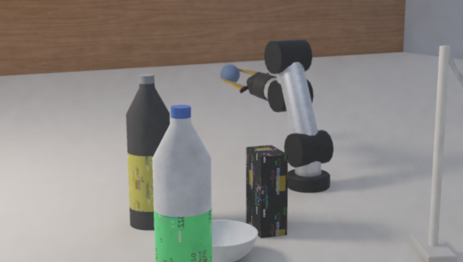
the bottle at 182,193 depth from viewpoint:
1005mm
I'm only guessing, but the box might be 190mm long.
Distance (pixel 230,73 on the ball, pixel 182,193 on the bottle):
999mm
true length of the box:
183mm
